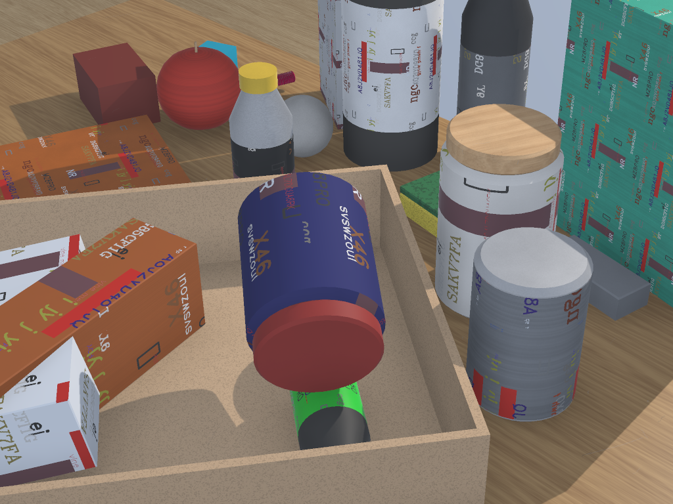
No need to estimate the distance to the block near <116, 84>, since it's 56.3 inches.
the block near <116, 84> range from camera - 56.3 inches
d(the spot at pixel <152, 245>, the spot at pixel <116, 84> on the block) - 17.5 inches
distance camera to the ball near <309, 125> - 53.2 inches
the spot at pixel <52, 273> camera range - 40.1 inches
